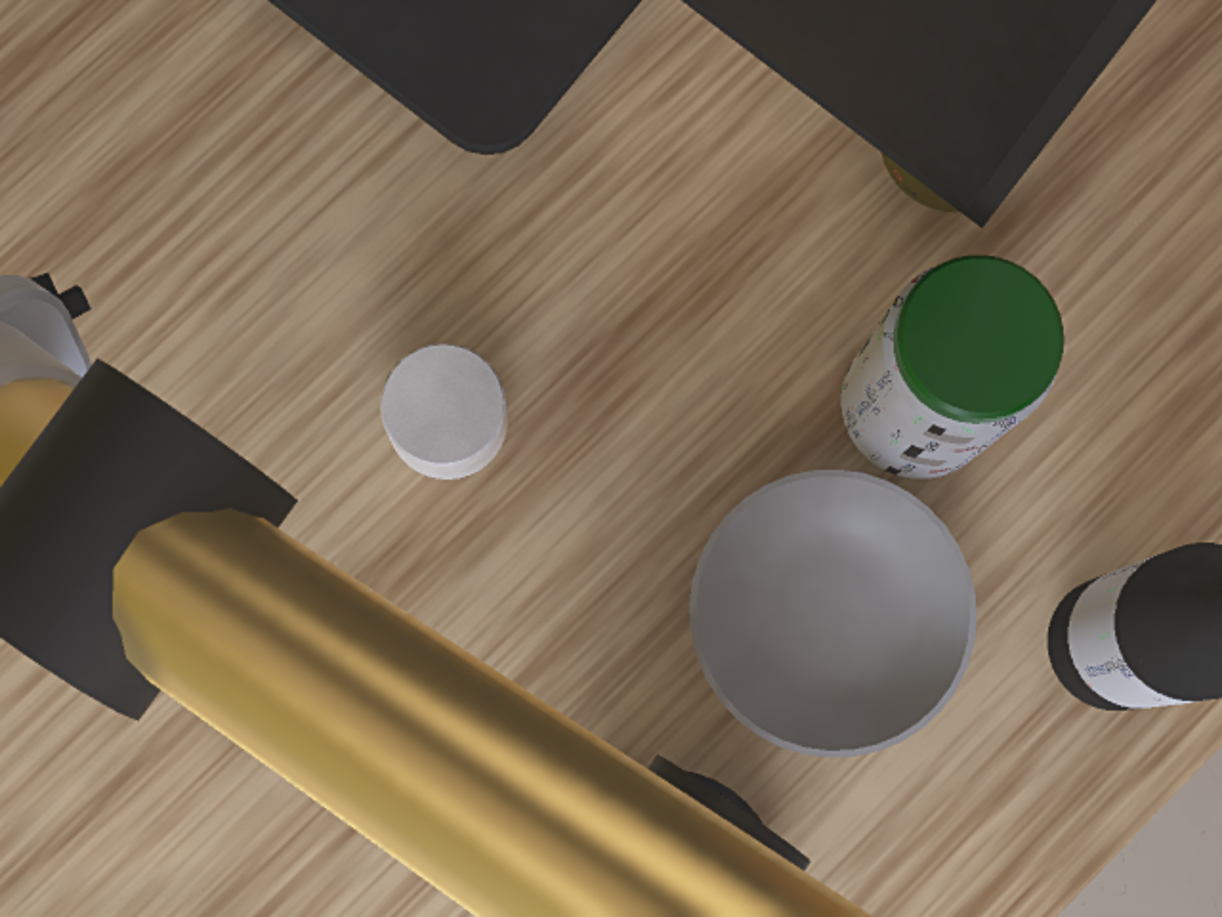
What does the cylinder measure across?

0.053m

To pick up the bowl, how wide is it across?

0.124m

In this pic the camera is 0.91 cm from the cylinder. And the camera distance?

About 0.905m, going by the photo. Is 0.91 cm a typo?

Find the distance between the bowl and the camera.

0.934m

